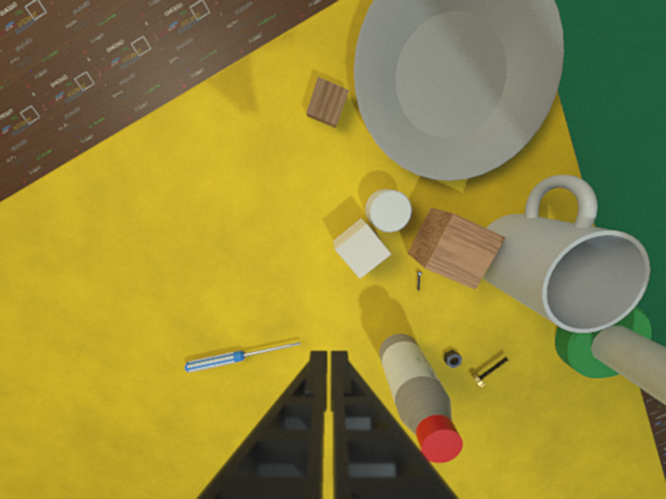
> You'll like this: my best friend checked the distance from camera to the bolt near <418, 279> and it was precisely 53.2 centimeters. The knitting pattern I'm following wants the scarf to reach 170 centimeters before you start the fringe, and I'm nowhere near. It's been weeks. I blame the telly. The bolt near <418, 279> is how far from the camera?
53.2 centimeters
